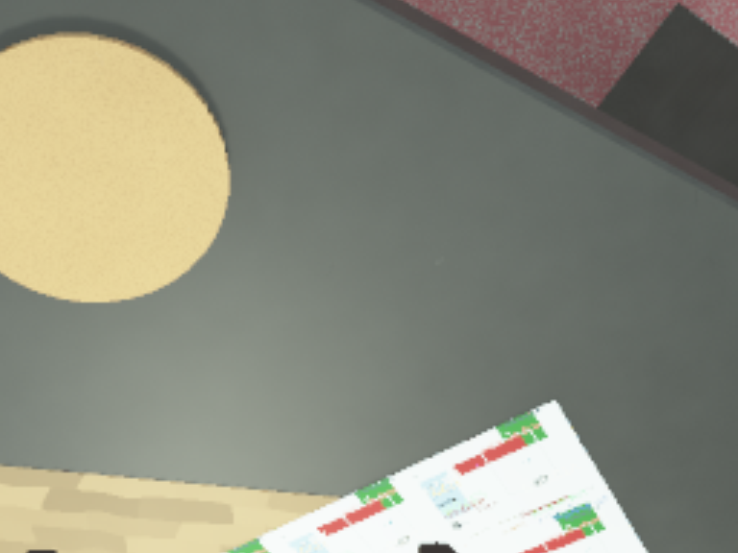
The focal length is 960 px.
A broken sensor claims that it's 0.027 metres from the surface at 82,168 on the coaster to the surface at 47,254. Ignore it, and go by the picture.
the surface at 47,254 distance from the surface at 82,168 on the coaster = 0.037 metres
